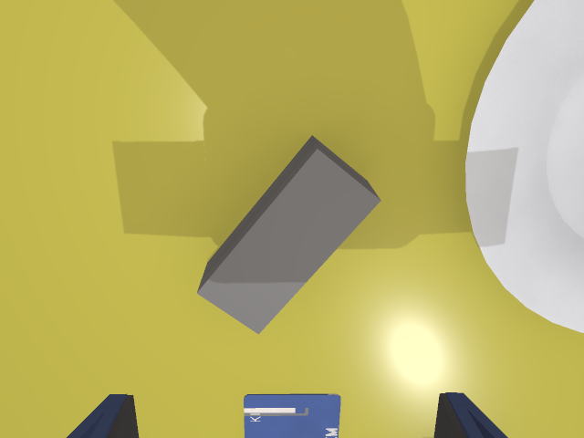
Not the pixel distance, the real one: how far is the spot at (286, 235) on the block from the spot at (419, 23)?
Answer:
0.104 meters
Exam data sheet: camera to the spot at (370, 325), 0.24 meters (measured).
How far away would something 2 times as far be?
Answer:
0.48 meters
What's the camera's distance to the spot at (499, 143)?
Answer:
0.195 meters
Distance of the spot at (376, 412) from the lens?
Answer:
0.26 meters
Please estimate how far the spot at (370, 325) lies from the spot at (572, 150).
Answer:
0.127 meters
